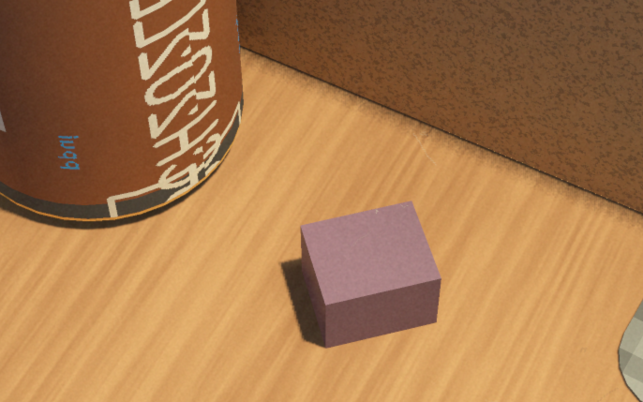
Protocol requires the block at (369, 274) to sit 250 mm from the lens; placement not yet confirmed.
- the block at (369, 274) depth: 287 mm.
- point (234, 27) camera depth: 304 mm.
